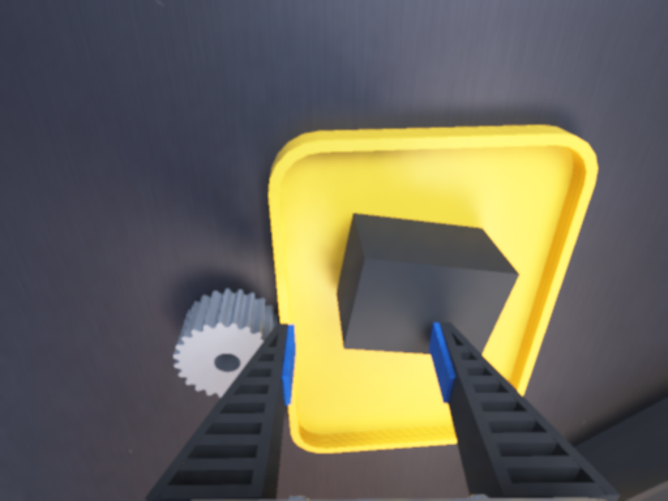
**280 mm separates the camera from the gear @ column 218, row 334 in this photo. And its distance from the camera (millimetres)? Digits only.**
280

